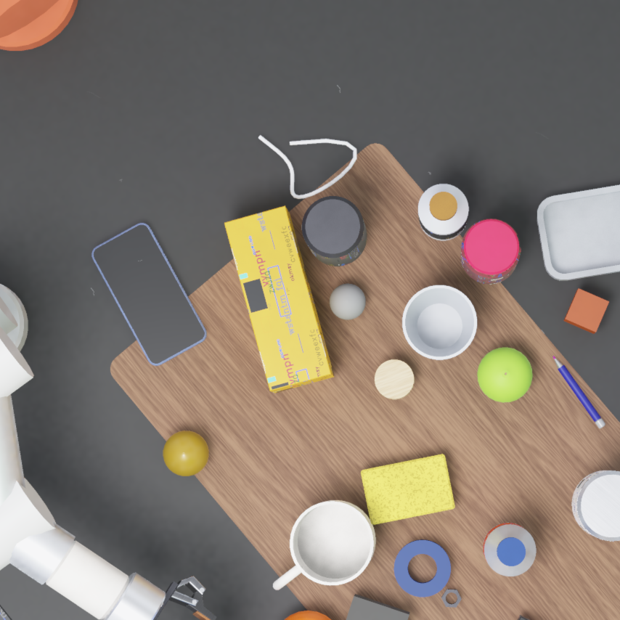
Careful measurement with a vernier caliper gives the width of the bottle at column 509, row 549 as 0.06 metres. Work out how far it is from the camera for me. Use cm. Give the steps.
True span ≈ 6.0 cm (as stated)
Endpoints: (489, 530), (528, 568)
Span in the image = √((528 − 489)² + (568 − 530)²) = 54 px
Focal length ≈ 2470 px
Depth = focal length × true span / span in the image = 2470 × 6.0 / 54 = 274.4 cm
